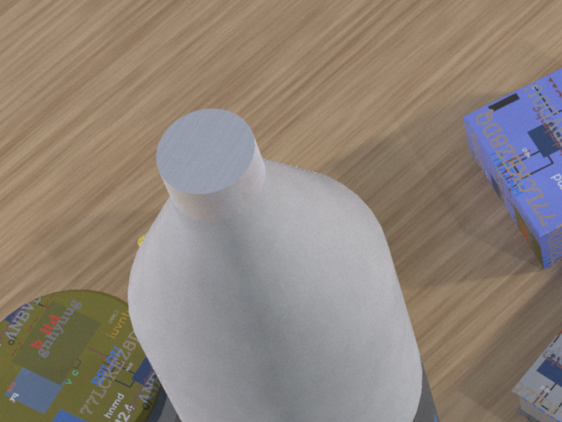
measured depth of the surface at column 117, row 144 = 100.6 centimetres.
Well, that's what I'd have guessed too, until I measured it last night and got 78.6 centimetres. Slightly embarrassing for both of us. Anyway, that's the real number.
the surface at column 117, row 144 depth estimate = 78.6 centimetres.
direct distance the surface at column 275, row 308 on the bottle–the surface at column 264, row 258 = 1.4 centimetres.
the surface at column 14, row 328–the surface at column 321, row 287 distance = 15.9 centimetres.
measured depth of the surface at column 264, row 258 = 49.4 centimetres.
